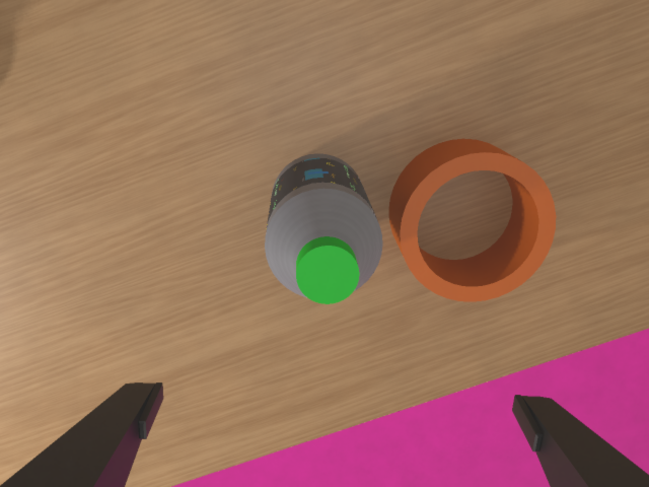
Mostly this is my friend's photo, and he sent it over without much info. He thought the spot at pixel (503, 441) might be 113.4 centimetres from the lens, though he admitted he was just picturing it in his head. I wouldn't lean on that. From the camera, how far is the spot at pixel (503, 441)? 144.8 centimetres
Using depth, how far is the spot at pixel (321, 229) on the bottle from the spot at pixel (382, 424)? 121 centimetres
